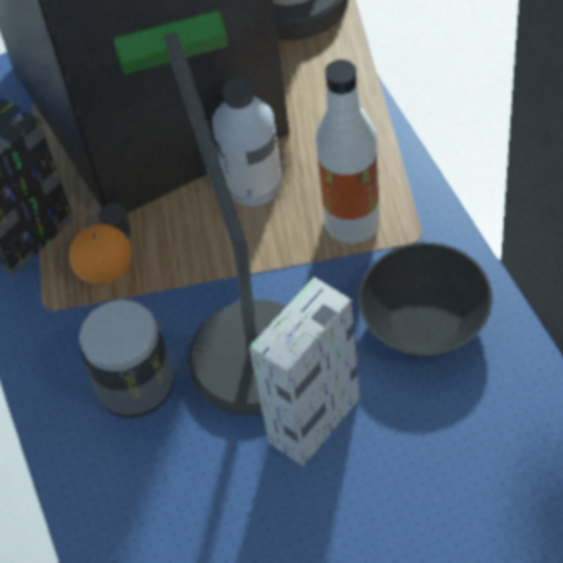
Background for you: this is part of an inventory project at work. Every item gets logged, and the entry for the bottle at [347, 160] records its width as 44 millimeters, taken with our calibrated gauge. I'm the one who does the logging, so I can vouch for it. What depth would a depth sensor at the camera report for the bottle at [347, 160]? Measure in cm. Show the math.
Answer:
Physical size = 4.4 cm (your figure)
Edges: (318, 153), (377, 147)
Size in pixels = √((377 - 318)² + (153 - 147)²) = 59 px
Focal length ≈ 1300 px
Depth = focal length · physical size / size in pixels = 1300 · 4.4 / 59 = 96.9 cm
